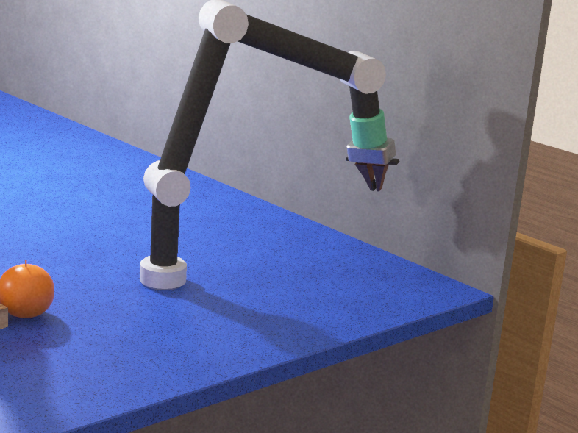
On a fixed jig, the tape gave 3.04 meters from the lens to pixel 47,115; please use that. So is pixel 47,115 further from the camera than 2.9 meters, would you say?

yes

